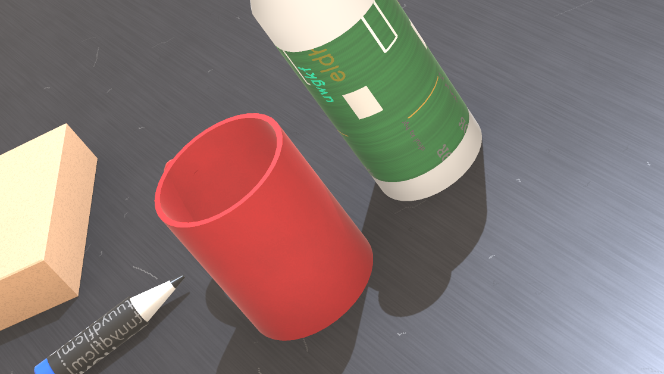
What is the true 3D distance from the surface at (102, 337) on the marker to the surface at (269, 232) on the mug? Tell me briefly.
Roughly 0.15 m in a straight line.
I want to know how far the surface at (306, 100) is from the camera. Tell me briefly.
It's roughly 0.918 m from the lens.
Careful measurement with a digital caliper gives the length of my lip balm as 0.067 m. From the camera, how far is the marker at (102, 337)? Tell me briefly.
Looks like 0.84 m.
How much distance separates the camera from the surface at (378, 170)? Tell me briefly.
0.798 m or so.
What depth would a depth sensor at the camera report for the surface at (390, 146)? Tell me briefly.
The camera is 0.78 m from the surface at (390, 146).
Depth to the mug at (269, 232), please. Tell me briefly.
Looks like 0.737 m.
